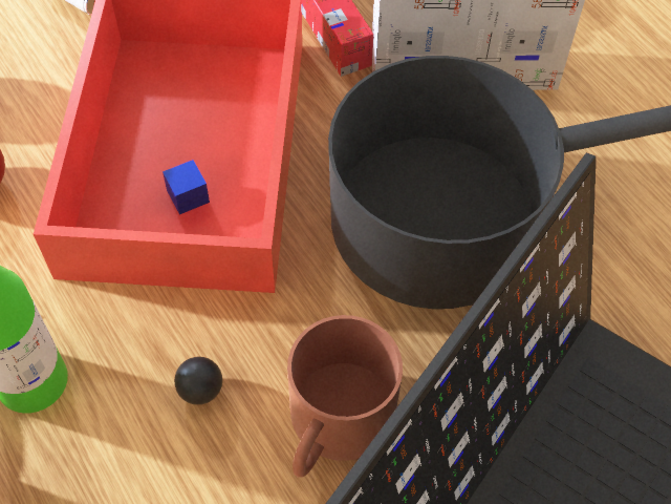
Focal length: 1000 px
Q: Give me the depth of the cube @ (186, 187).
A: 0.916 m
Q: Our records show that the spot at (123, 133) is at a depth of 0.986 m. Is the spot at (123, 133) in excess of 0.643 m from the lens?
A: yes
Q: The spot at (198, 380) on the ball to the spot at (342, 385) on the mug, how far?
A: 0.122 m
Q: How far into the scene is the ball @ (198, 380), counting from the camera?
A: 0.81 m
